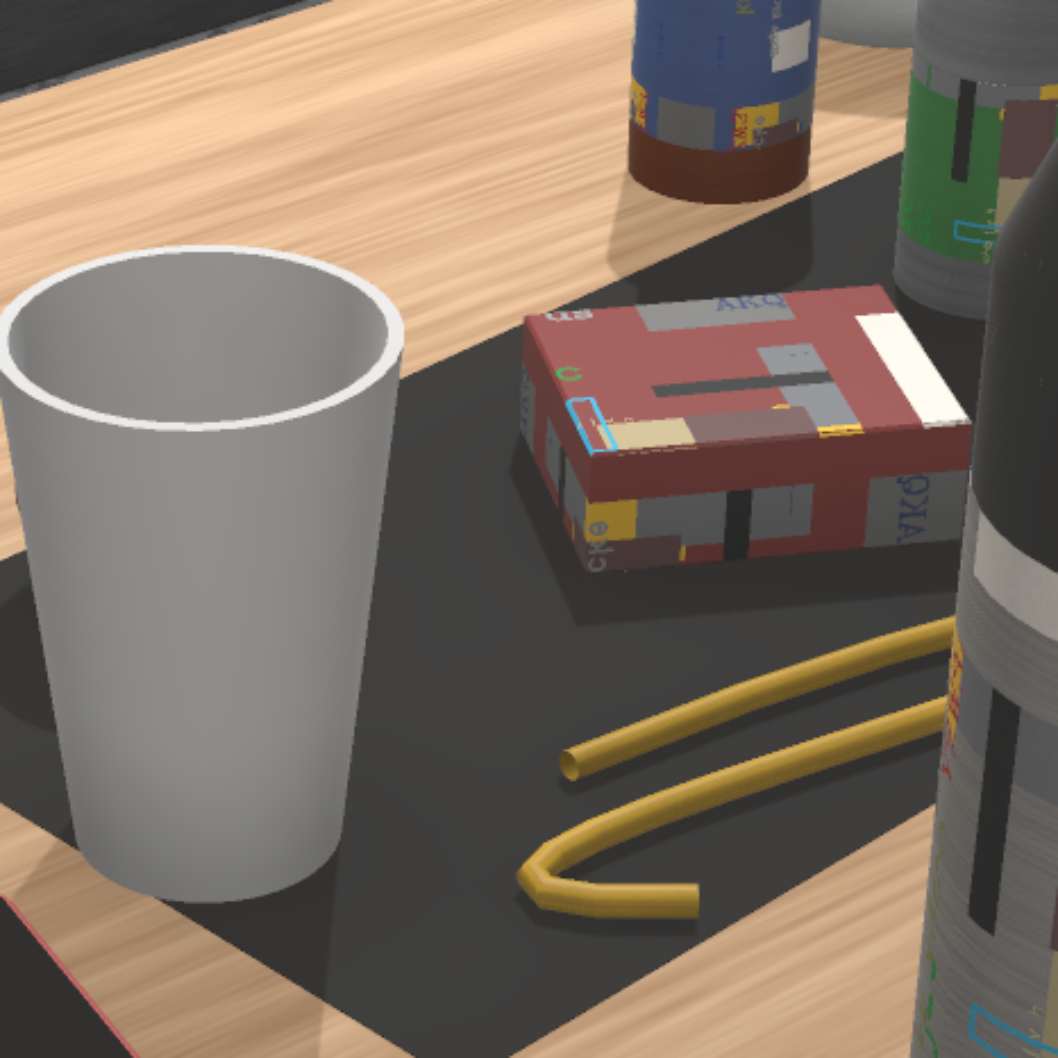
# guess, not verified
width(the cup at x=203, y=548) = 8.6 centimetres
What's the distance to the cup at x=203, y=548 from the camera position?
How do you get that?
Actual size ~ 6.5 cm
Endpoints: (35, 601), (377, 542)
Size in the image = sqrt((377 - 35)**2 + (601 - 542)**2) = 347 px
Focal length ~ 3950 px
Distance from the camera = focal length * actual size / size in the image = 3950 * 6.5 / 347 = 74.0 cm
